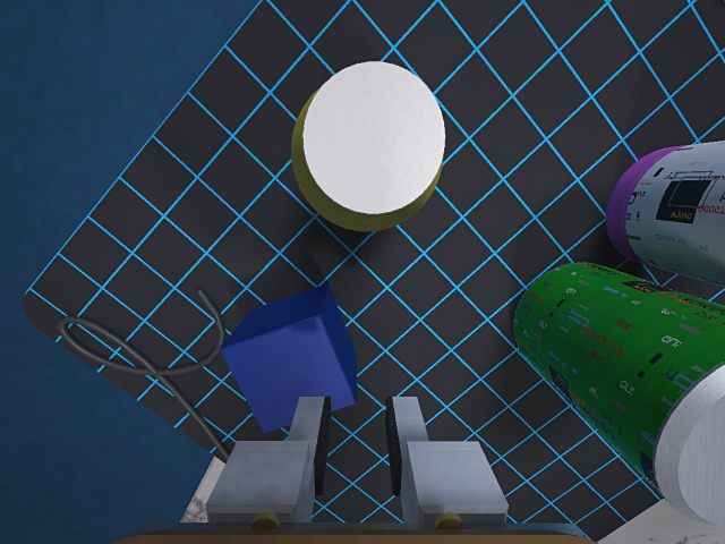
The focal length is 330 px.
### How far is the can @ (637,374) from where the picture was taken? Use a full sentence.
The depth of the can @ (637,374) is 12.1cm.

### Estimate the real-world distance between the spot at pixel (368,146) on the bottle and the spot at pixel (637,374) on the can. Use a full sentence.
The distance from the spot at pixel (368,146) on the bottle to the spot at pixel (637,374) on the can is 12.8cm.

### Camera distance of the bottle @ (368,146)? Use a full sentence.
Seen from the camera, the bottle @ (368,146) lies at a depth of 7cm.

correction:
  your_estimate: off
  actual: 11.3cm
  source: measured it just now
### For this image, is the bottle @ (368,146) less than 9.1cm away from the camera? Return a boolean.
false

